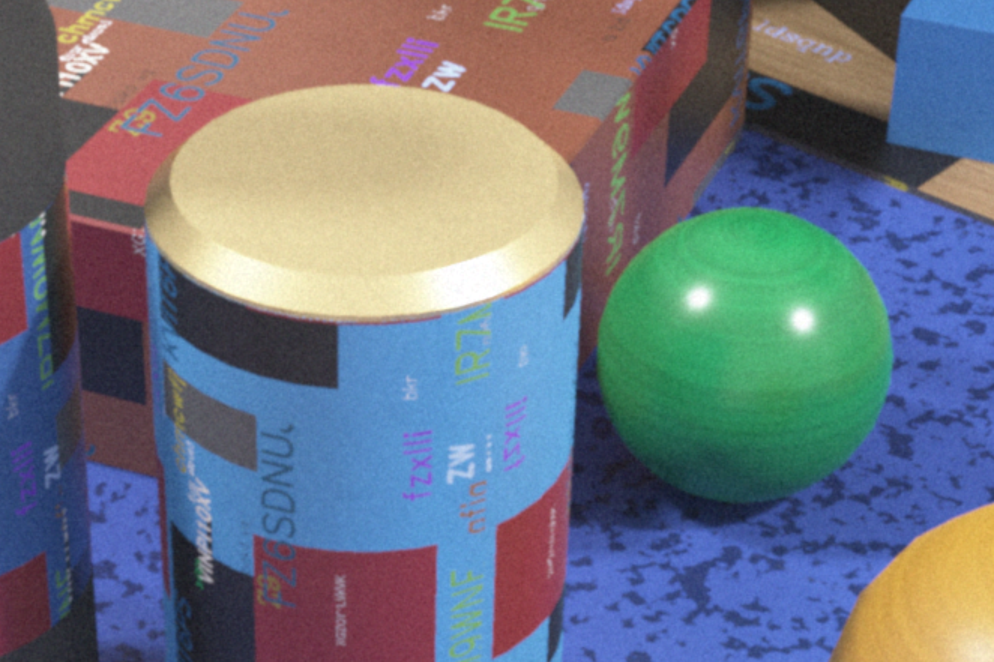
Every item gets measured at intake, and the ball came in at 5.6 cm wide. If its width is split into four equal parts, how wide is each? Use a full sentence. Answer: That would be 1.4 cm.
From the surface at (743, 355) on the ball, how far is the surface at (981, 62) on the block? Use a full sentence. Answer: The 3D distance between the surface at (743, 355) on the ball and the surface at (981, 62) on the block comes to 16.7 cm.
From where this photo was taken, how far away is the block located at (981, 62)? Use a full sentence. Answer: The block located at (981, 62) has a depth from the camera of 69.1 cm.
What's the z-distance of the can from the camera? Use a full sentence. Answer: The range from the camera to the can is 45 cm.
